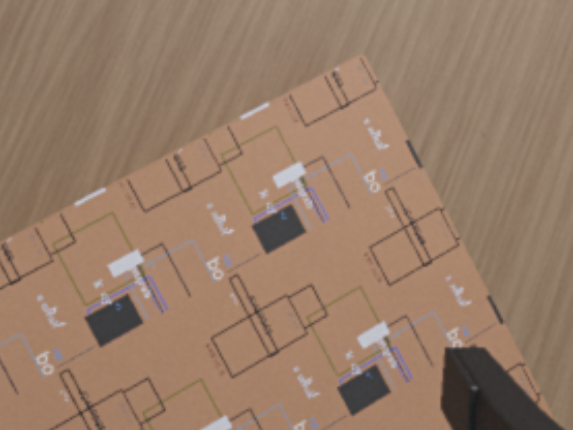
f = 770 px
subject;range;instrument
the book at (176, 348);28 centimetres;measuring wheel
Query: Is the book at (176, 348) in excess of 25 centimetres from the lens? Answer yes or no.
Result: yes
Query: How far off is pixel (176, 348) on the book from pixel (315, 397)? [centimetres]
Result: about 5 centimetres
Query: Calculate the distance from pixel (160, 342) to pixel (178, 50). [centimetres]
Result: about 11 centimetres
